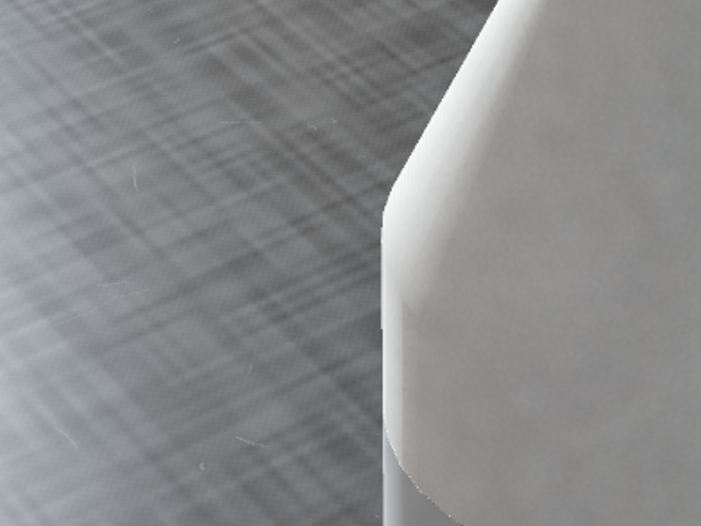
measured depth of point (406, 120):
70 cm.
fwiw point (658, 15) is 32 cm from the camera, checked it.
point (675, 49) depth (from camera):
32 cm.
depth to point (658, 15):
32 cm.
